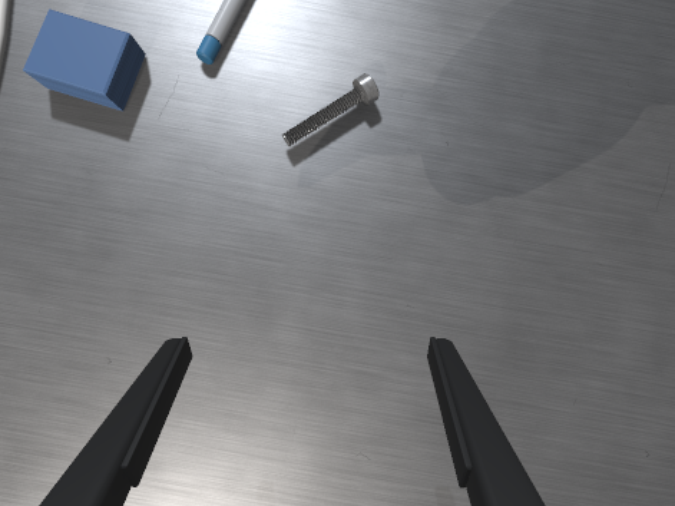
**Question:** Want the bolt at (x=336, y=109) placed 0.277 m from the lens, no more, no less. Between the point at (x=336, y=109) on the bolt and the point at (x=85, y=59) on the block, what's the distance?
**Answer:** 0.128 m

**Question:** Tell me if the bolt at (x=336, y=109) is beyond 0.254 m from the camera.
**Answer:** No.

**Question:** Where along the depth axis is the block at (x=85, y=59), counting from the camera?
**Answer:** It's roughly 0.191 m from the lens.

